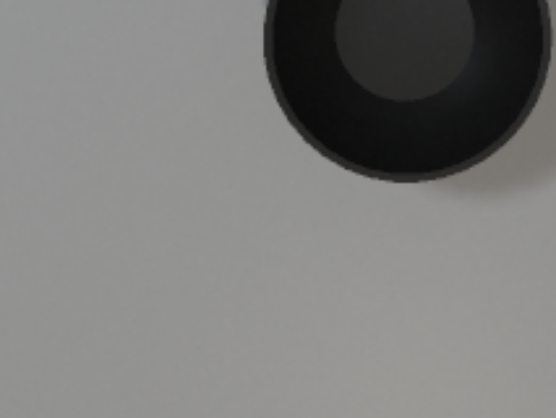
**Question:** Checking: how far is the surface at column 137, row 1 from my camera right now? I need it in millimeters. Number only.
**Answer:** 396

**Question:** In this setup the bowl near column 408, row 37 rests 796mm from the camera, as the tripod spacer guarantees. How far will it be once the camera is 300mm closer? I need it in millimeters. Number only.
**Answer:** 496

